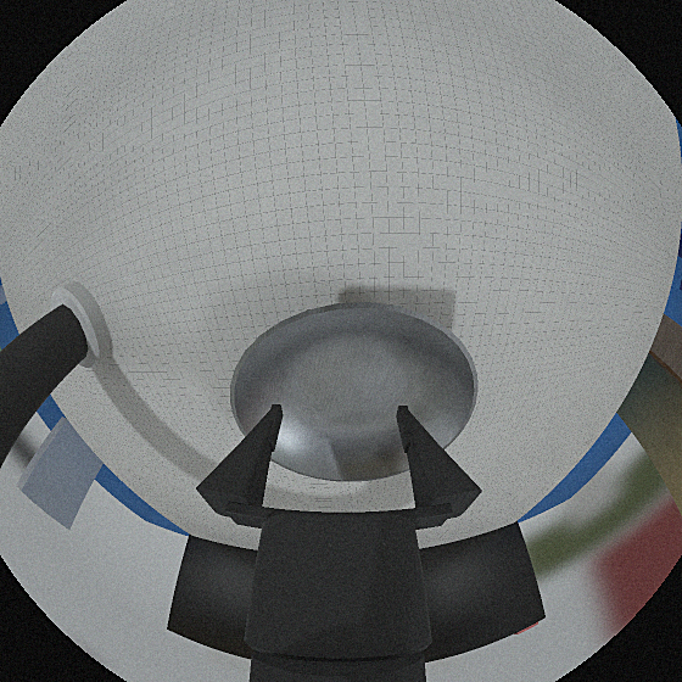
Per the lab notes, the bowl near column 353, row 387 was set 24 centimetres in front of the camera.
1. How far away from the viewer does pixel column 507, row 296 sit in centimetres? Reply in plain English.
19.6 centimetres.
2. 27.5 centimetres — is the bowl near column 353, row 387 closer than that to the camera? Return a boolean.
true
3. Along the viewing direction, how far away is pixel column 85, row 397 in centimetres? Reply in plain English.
27.8 centimetres from the camera.
